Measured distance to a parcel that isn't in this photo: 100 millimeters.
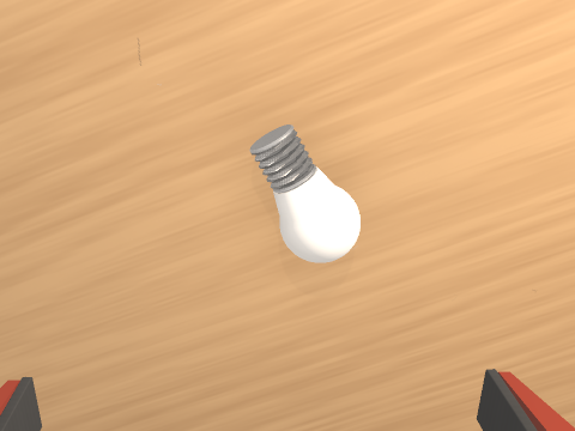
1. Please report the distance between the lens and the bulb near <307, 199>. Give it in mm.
Along the camera's viewing axis, the bulb near <307, 199> is 267 mm out.
